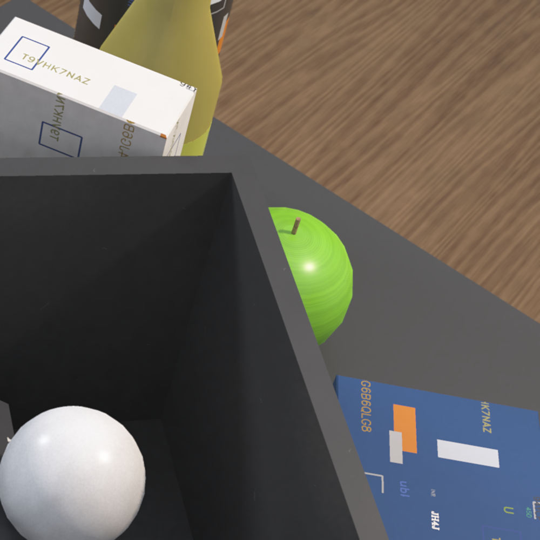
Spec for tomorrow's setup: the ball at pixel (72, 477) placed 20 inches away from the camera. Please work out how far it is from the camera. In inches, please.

22 inches

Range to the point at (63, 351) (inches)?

27 inches

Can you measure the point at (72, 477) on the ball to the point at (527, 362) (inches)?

13.7 inches

